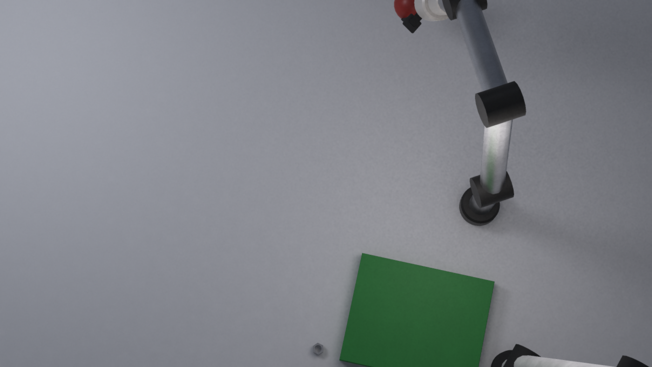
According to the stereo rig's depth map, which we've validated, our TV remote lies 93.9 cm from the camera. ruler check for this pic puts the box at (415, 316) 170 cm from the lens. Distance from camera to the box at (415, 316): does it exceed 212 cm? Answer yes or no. no
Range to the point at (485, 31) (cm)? 146
